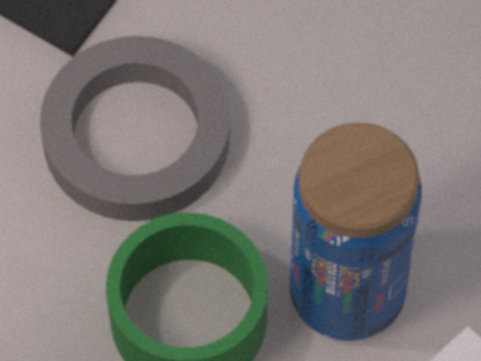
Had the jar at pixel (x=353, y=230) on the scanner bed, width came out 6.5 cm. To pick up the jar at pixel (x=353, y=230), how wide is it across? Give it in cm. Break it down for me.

Actual size = 6.5 cm (your figure)
There's nothing to calculate: the width is 6.5 cm.
